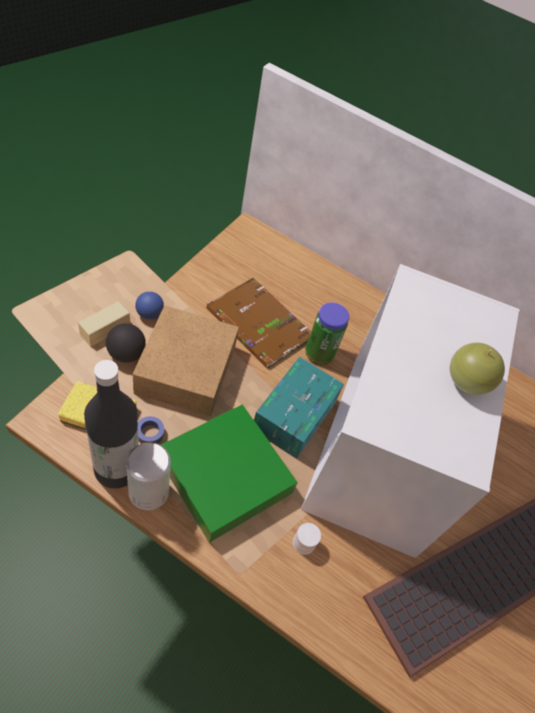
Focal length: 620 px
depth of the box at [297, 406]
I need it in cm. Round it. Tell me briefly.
110 cm, roughly.
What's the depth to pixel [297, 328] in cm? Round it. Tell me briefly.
Approximately 127 cm.
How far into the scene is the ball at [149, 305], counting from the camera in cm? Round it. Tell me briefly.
About 120 cm.
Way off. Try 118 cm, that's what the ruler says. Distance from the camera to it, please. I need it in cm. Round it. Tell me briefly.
That's 118 cm.
